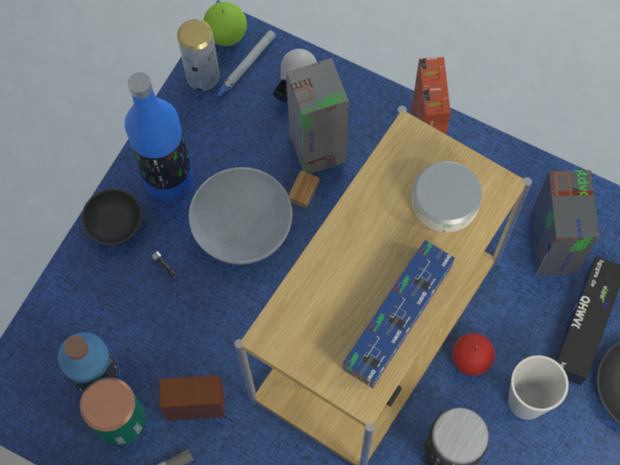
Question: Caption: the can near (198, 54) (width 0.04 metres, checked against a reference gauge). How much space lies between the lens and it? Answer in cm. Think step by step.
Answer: Real span = 4.0 cm (as stated)
Edge pixels: (182, 58), (215, 51)
Apparent span = √((215 − 182)² + (58 − 51)²) = 34 px
Focal length ≈ 1160 px
Distance = focal length × real span / apparent span = 1160 × 4.0 / 34 = 136.5 cm
